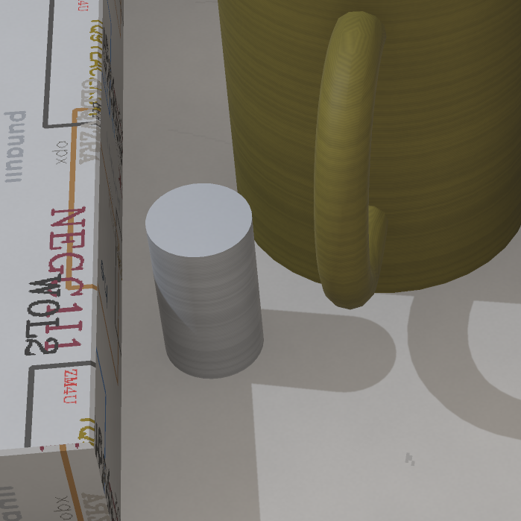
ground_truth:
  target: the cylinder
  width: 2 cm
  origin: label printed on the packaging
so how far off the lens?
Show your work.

True span ~ 2.0 cm (given)
Endpoints: (155, 286), (257, 275)
Span in the image = sqrt((257 - 155)**2 + (286 - 275)**2) = 103 px
Focal length ~ 1620 px
Depth = focal length * true span / span in the image = 1620 * 2.0 / 103 = 31.5 cm
